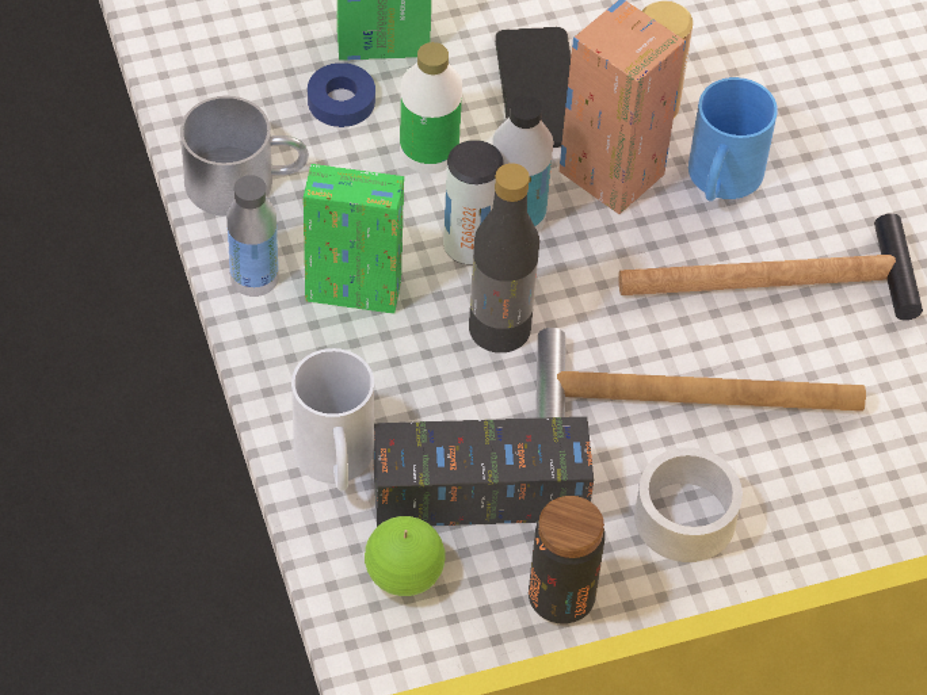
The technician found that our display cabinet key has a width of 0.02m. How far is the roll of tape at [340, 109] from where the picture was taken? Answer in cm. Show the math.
Real size ≈ 6.7 cm
Edge pixels: (308, 94), (374, 94)
Size in pixels = 374 − 308 = 66 px
Focal length ≈ 2650 px
Distance from the camera = focal length × real size / size in pixels = 2650 × 6.7 / 66 = 269.0 cm
